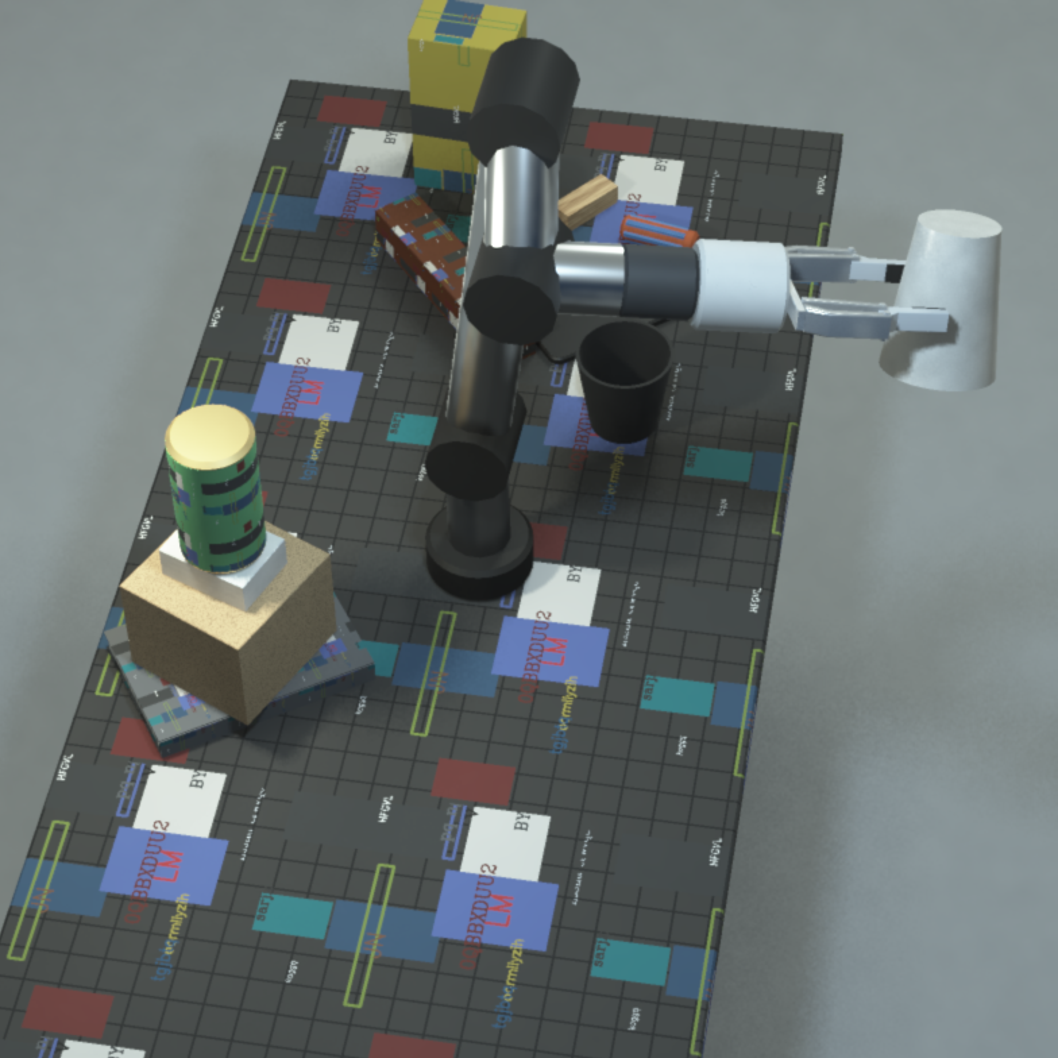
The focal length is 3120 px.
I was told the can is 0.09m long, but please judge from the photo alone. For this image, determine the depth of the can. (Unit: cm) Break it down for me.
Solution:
True size ≈ 13.1 cm
Endpoints: (205, 405), (228, 570)
Apparent size = √((228 − 205)² + (570 − 405)²) = 167 px
Distance from the camera = focal length × true size ÷ apparent size = 3120 × 13.1 ÷ 167 = 244.7 cm
